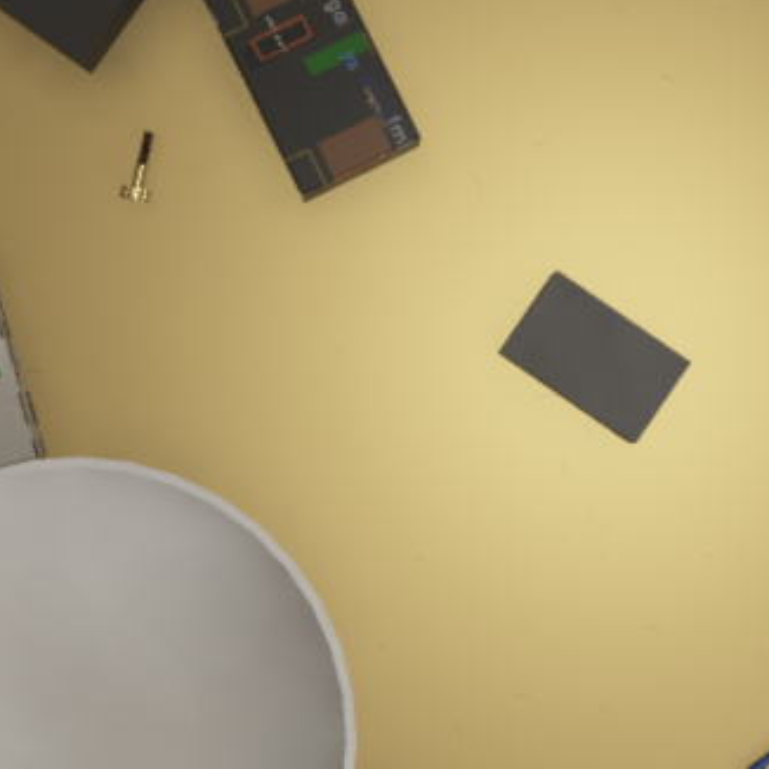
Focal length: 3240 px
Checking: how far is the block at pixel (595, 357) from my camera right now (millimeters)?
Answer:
1000mm
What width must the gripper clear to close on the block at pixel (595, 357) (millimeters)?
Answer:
31mm
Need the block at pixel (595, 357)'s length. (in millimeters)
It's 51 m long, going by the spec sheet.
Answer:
That 51 m doesn't fit this picture. I'd estimate 51mm.
